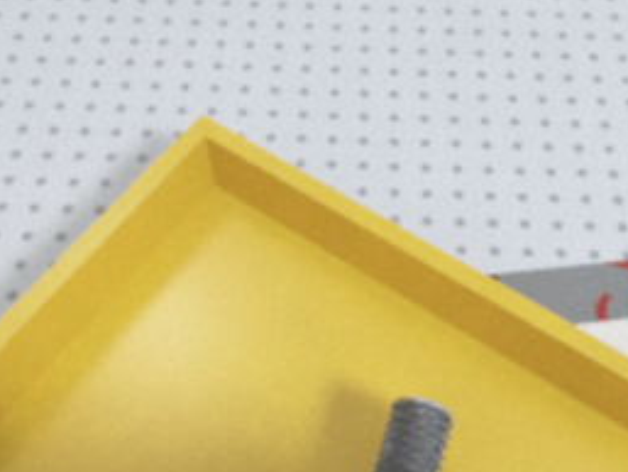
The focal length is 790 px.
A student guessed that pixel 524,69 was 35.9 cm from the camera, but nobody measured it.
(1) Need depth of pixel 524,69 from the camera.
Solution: 27.3 cm.
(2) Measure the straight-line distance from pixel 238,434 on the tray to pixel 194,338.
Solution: 3 cm.
